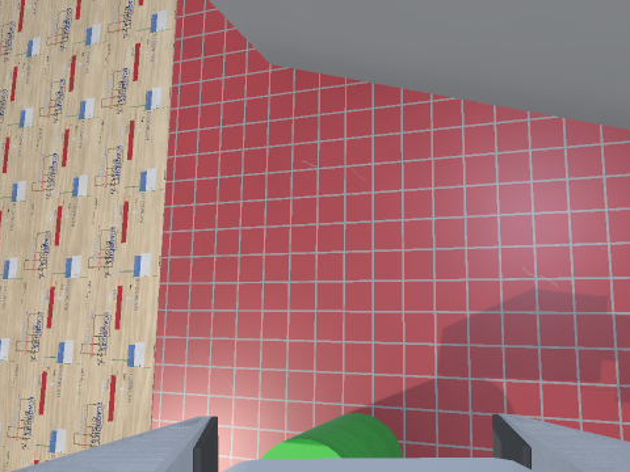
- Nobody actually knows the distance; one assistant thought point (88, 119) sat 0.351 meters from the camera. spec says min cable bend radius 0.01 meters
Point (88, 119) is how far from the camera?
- 1.451 meters
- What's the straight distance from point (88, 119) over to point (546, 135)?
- 1.429 meters
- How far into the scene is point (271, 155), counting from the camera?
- 0.256 meters
